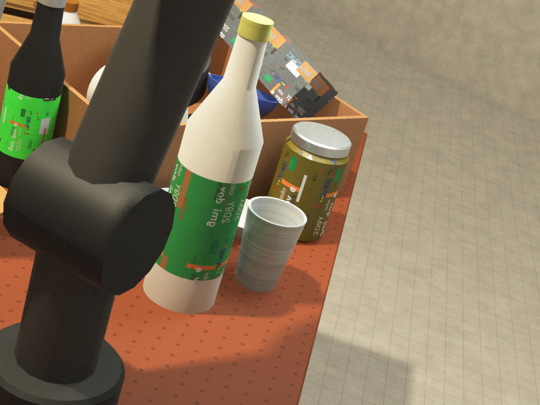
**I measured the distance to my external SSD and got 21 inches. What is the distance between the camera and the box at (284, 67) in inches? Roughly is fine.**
About 52 inches

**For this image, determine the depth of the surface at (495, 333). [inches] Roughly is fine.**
About 100 inches

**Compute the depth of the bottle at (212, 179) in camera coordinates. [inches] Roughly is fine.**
About 38 inches

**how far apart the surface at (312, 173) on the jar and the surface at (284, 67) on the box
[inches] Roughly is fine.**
About 8 inches

